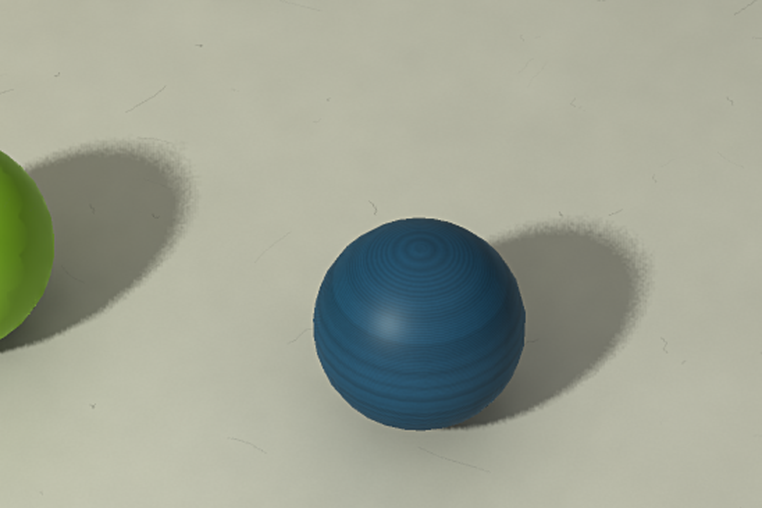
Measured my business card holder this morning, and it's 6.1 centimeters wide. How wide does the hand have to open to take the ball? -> 5.5 centimeters
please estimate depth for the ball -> 53.7 centimeters
